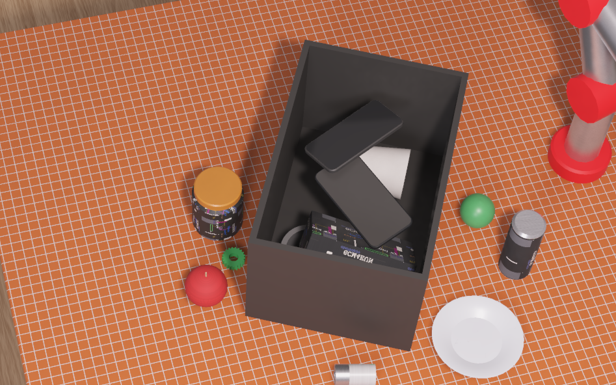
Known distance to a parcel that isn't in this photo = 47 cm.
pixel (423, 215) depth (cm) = 237
